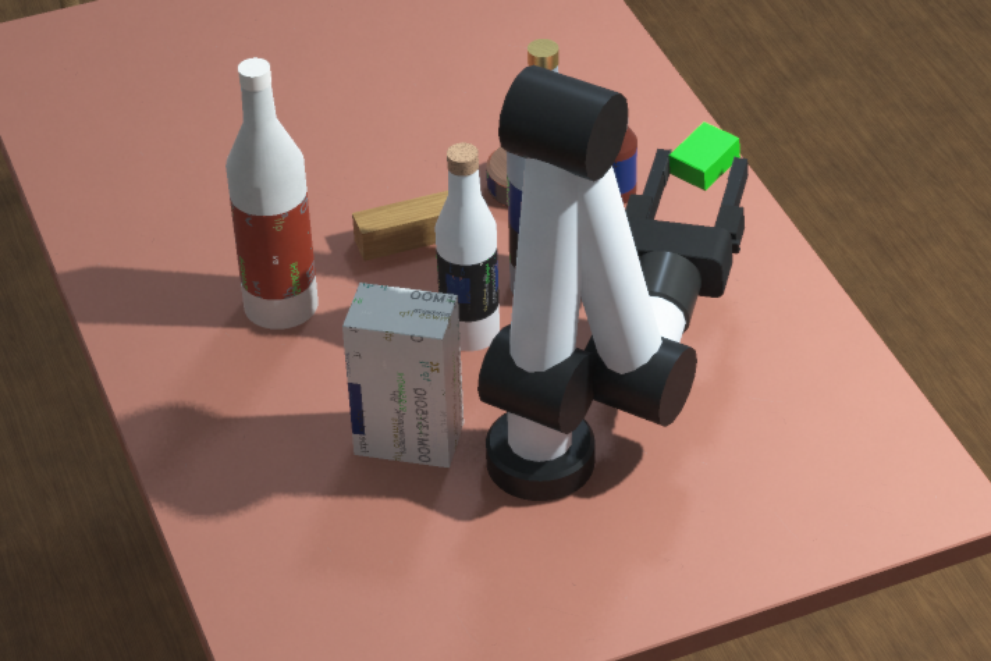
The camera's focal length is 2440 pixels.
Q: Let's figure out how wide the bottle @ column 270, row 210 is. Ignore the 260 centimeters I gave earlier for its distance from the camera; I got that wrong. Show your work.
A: Distance from the camera ≈ 238.5 cm
Edge pixels: (229, 198), (305, 188)
Size in pixels = √((305 − 229)² + (198 − 188)²) = 77 px
Physical size = distance from the camera × size in pixels / focal length = 238.5 × 77 / 2440 = 7.5 cm
